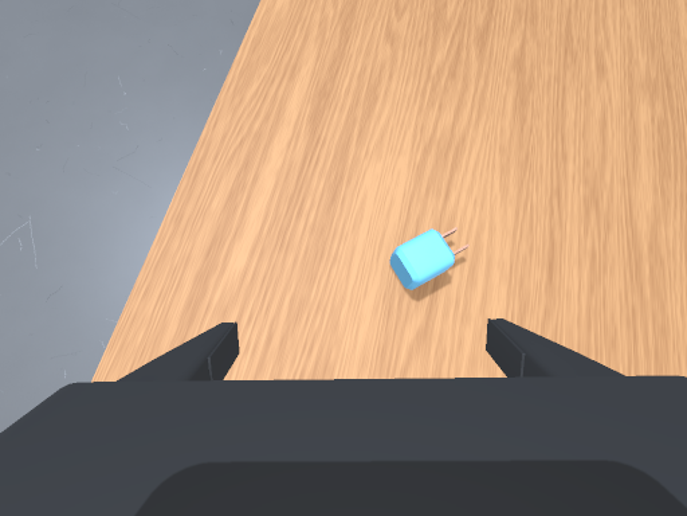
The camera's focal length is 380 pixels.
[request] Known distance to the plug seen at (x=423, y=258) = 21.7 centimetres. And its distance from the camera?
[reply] 21.7 centimetres
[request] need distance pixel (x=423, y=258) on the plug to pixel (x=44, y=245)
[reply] 22.5 centimetres
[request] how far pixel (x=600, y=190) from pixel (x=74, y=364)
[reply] 35.7 centimetres
